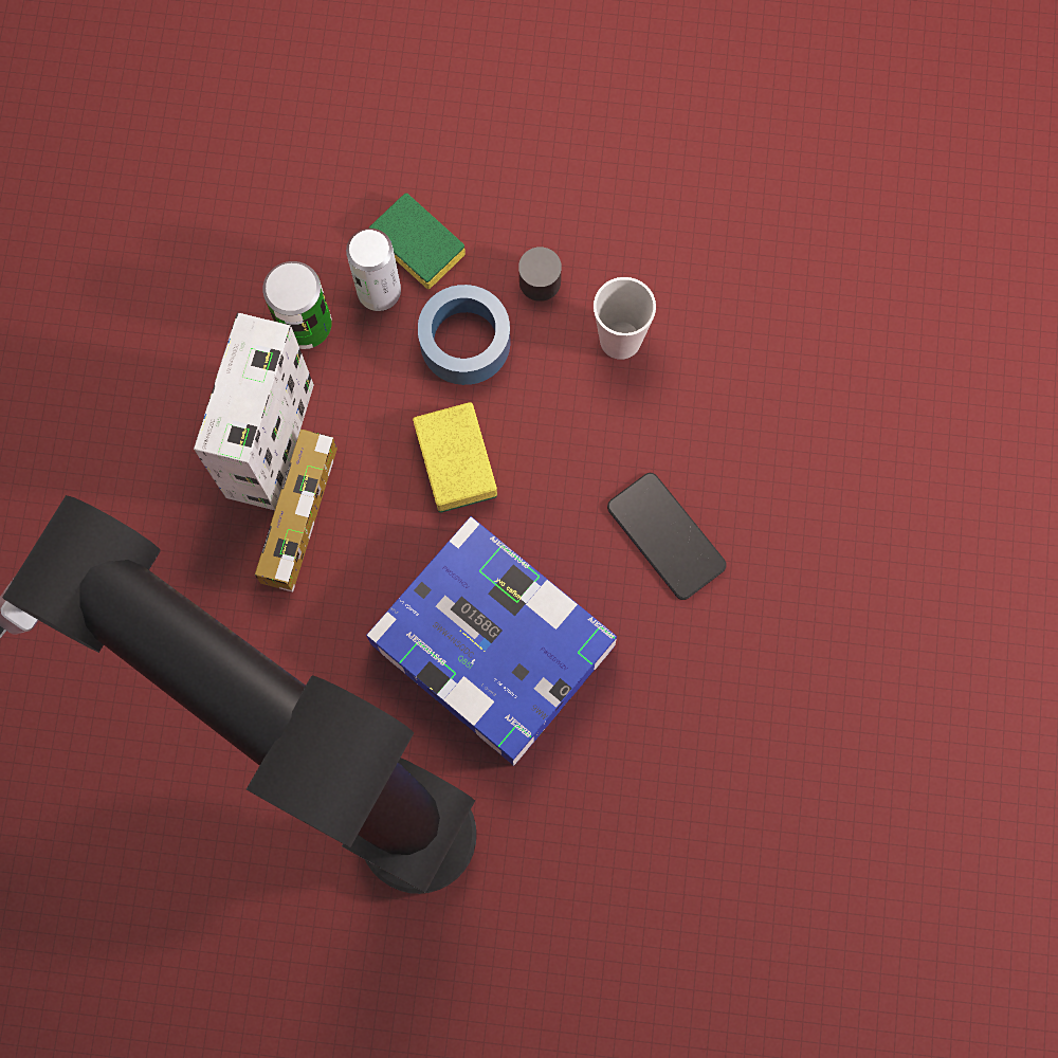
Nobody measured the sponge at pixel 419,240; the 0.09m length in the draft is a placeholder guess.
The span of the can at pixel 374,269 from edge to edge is 0.05m.
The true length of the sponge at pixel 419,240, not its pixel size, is 0.11m.
